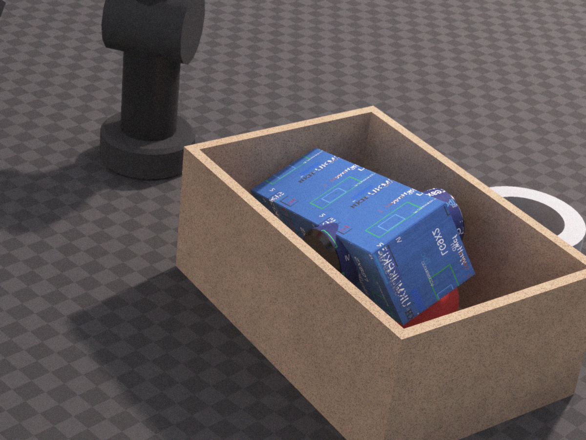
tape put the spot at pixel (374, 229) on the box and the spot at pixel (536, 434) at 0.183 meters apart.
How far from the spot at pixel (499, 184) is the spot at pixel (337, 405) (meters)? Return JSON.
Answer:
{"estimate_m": 0.402}
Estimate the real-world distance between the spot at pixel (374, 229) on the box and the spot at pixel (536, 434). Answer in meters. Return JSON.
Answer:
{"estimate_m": 0.183}
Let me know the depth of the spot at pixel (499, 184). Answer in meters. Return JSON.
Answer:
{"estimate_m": 1.238}
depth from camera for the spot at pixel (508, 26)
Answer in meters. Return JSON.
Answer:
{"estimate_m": 1.573}
